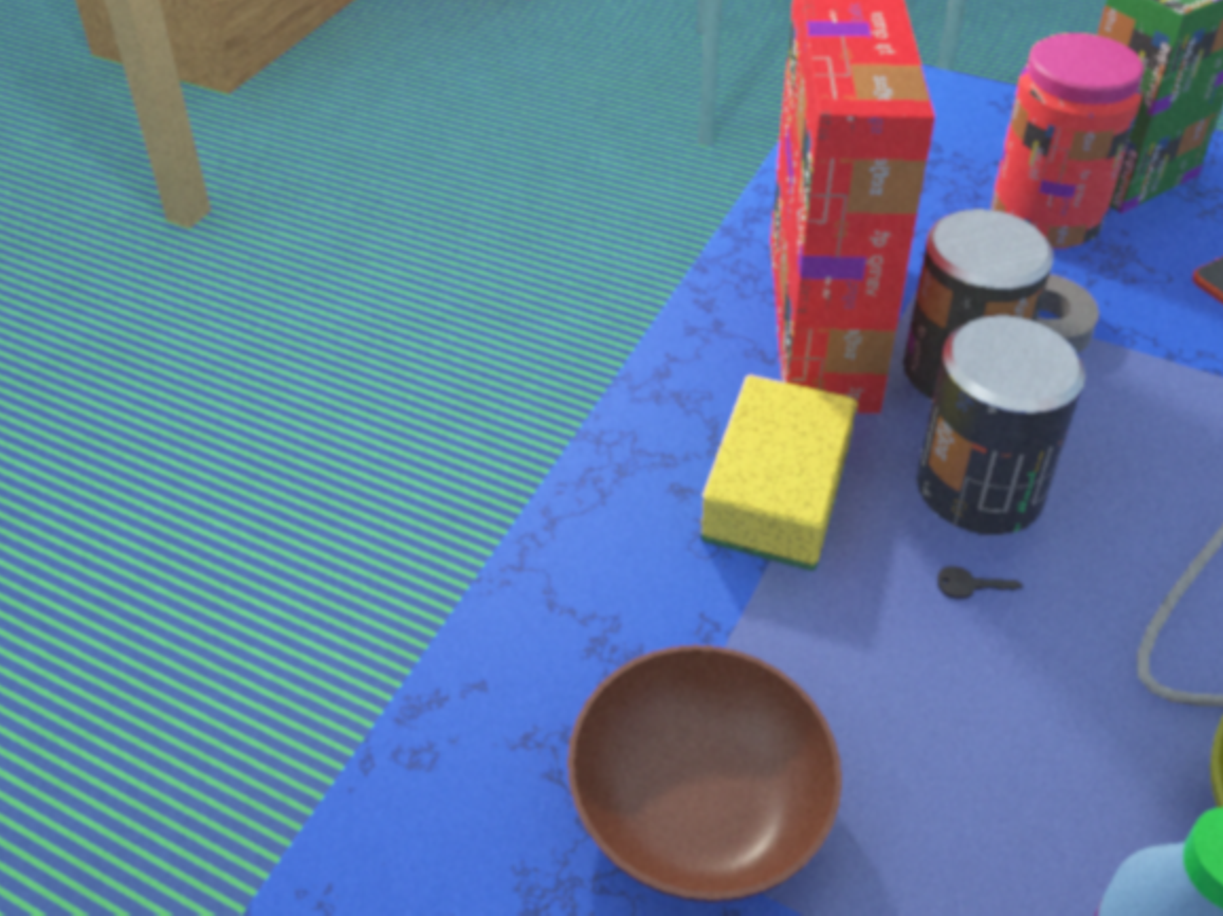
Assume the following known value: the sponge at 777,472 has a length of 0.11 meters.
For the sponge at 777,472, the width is 0.07 meters.
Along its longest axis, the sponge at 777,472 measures 0.11 meters.
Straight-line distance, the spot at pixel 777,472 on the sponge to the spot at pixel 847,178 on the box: 0.175 meters.
